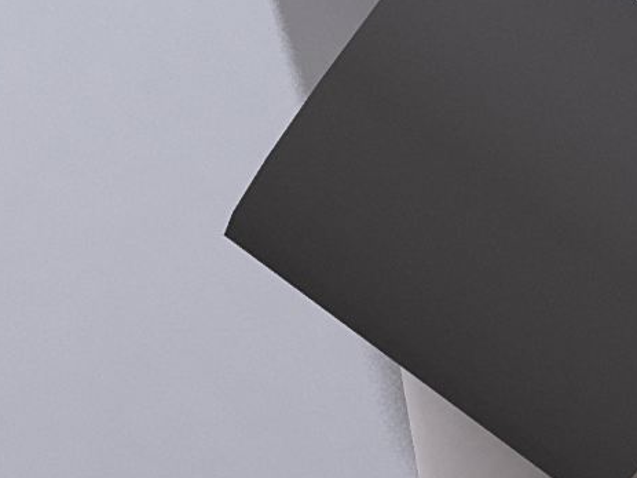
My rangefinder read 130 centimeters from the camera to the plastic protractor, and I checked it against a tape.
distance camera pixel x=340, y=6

Approx. 141.7 centimeters

